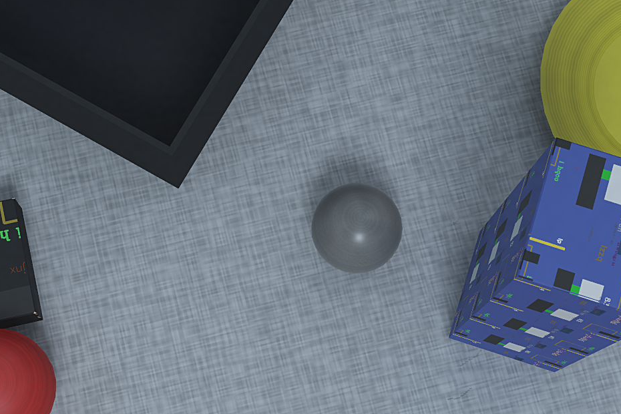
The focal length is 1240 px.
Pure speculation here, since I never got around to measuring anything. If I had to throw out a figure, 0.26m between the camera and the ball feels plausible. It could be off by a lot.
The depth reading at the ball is 0.75m.
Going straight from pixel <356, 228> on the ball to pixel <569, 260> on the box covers 0.18m.
